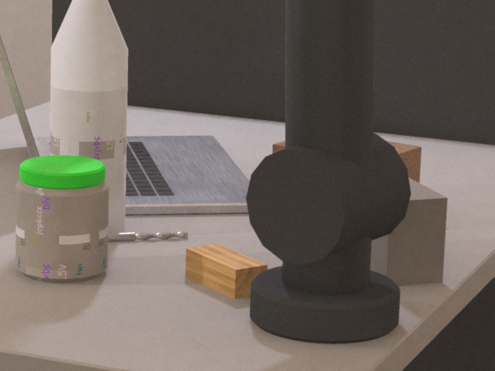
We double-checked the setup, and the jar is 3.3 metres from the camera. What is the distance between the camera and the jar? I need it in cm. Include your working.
Distance from the camera ~ 330.0 cm (from the question)
No estimate is needed, so the answer is 330.0 cm.
